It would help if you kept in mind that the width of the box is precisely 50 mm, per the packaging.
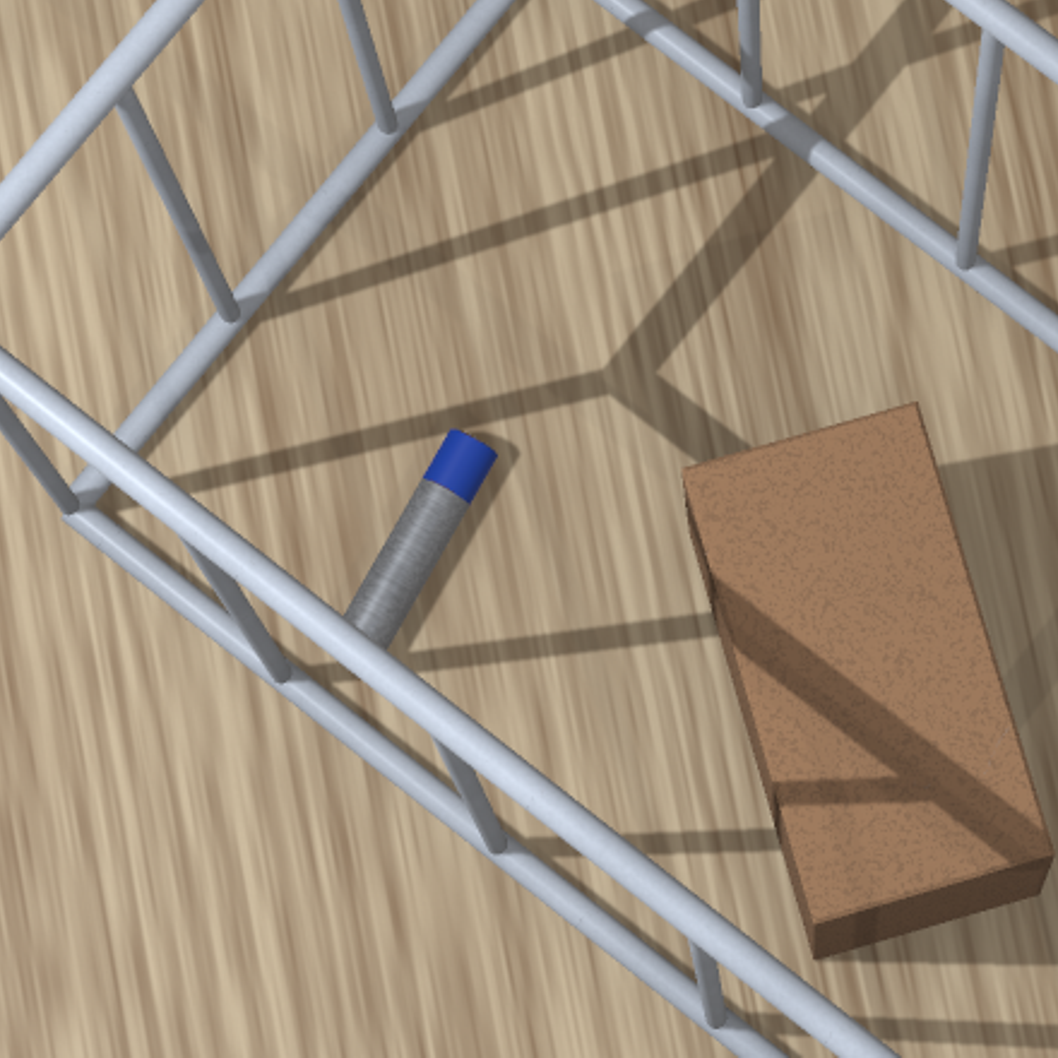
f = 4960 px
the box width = 50 mm
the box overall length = 102 mm
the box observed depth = 971 mm
